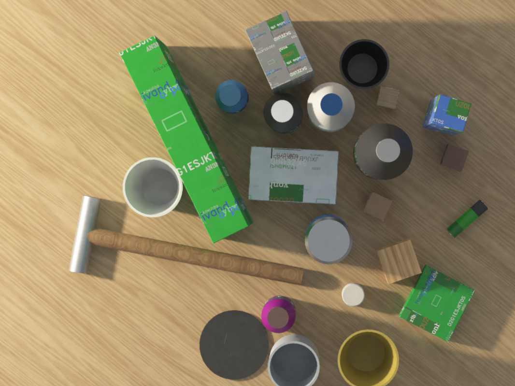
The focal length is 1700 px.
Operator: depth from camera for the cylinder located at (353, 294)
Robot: 2.44 m.
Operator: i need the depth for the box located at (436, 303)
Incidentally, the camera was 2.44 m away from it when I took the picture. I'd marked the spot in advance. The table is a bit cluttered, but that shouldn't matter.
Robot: 2.44 m.
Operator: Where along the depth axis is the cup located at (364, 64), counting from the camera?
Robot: 2.46 m.
